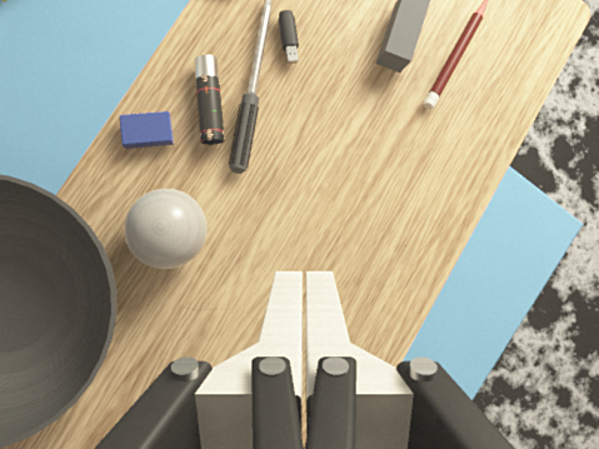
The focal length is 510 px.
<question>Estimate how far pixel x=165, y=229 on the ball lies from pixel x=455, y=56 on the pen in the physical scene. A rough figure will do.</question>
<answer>27cm</answer>
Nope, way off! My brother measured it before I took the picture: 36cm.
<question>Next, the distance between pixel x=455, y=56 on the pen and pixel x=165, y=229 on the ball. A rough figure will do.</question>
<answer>36cm</answer>
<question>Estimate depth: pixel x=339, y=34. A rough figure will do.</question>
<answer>55cm</answer>
